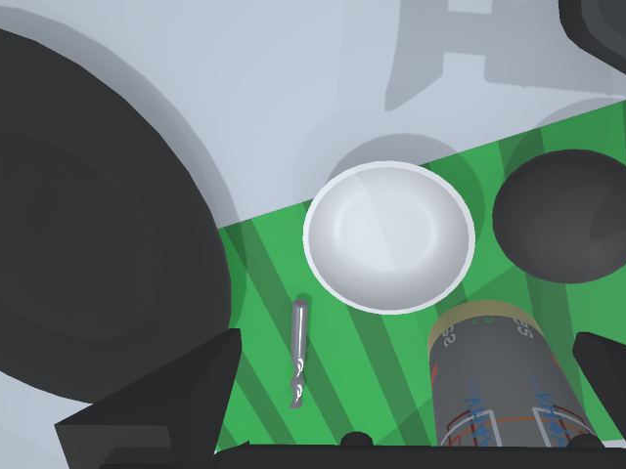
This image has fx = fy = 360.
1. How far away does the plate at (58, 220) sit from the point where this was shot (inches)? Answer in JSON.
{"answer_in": 9.6}
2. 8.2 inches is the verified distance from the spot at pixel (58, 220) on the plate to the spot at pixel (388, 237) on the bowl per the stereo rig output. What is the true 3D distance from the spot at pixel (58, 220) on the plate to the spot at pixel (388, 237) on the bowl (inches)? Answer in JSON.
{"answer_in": 8.2}
